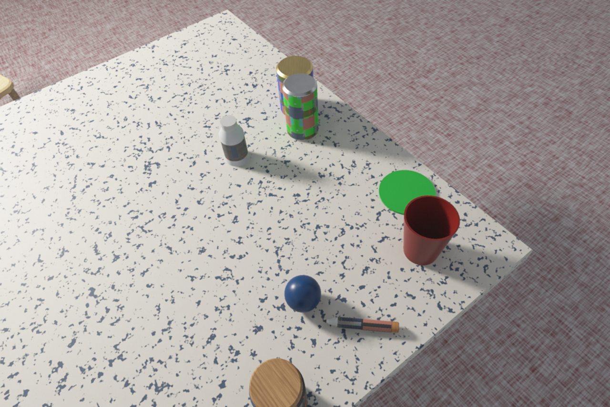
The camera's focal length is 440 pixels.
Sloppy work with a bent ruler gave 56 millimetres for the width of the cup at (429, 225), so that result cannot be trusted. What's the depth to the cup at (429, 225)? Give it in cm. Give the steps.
Real size ~ 8.3 cm
Opposite edges: (404, 230), (456, 231)
Apparent size = sqrt((456 - 404)**2 + (231 - 230)**2) = 52 px
Distance from the camera = focal length * real size / apparent size = 440 * 8.3 / 52 = 70.2 cm
